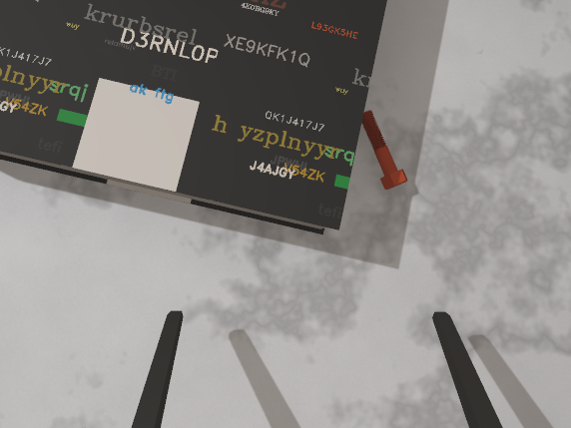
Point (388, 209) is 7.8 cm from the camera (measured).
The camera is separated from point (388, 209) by 7.8 cm.
